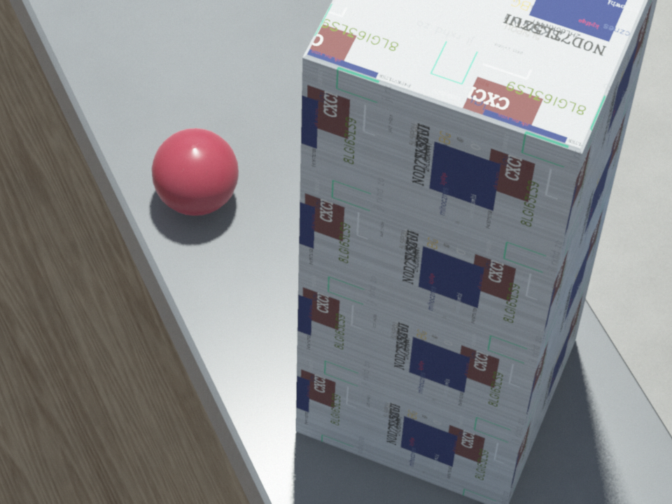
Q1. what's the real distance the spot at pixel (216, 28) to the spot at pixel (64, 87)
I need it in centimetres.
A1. 6.3 centimetres

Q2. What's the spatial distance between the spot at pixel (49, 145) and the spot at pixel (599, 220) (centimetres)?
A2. 123.2 centimetres

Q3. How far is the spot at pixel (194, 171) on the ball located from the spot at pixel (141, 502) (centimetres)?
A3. 95.6 centimetres

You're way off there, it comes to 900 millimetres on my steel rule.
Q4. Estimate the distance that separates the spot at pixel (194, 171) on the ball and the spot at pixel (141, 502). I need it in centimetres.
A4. 90 centimetres

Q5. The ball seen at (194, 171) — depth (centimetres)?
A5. 70.7 centimetres

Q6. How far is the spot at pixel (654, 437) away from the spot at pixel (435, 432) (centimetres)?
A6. 8.2 centimetres

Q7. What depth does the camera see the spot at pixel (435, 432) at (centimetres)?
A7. 64.9 centimetres

